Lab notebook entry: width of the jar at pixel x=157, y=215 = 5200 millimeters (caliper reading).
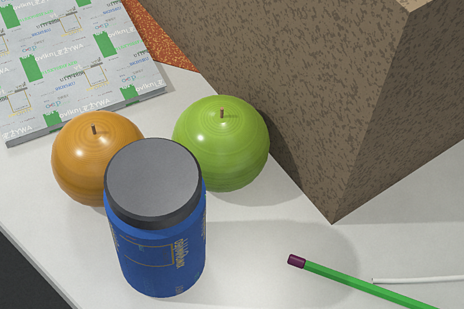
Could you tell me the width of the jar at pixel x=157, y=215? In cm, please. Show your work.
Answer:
5200 millimeters can't be right, so I'll go by the picture.
Distance from the camera ≈ 39.2 cm
Opposite edges: (107, 217), (205, 217)
Size in the image = 205 - 107 = 98 px
Focal length ≈ 660 px
Real size = distance from the camera × size in the image / focal length = 39.2 × 98 / 660 = 5.8 cm
